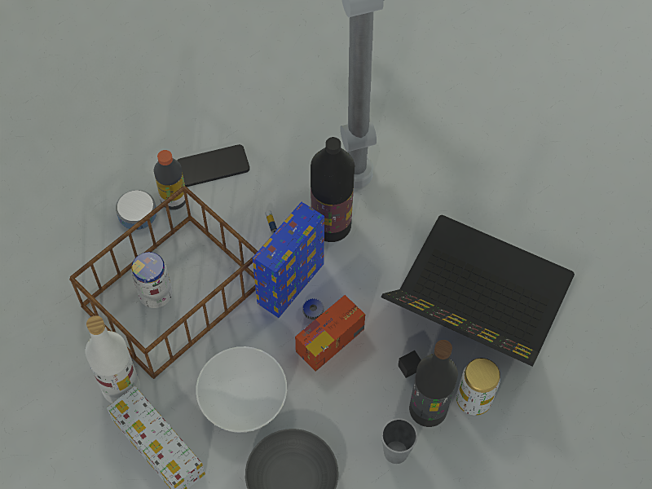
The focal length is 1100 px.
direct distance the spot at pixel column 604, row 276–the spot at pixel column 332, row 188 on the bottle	2 feet
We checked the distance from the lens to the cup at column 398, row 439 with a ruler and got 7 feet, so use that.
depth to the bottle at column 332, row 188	7 feet
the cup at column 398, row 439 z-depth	7 feet
